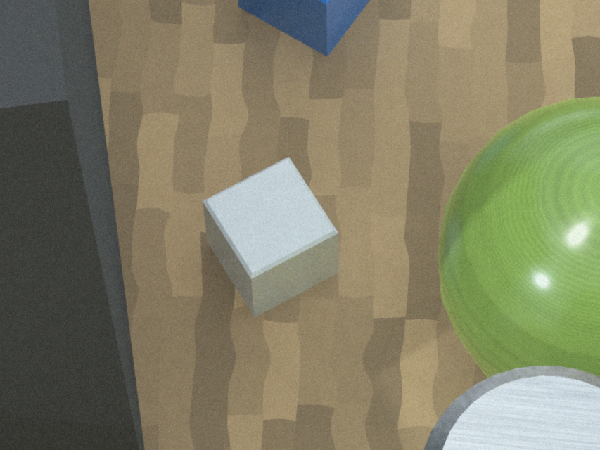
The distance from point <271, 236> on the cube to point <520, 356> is 7.9 centimeters.
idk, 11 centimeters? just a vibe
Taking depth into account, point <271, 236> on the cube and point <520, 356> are 7.9 centimeters apart.
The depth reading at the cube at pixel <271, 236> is 66.3 centimeters.
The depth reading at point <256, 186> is 66.9 centimeters.
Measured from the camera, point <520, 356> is 62 centimeters away.
